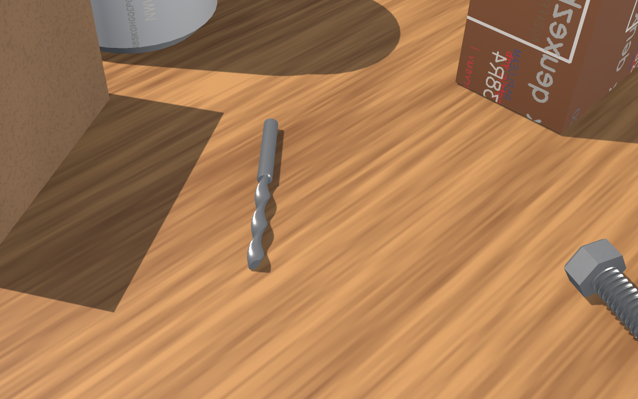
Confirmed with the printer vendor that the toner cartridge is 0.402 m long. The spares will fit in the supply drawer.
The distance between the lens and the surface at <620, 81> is 0.258 m.
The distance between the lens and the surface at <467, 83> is 0.251 m.
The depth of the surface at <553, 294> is 0.19 m.
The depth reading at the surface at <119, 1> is 0.243 m.
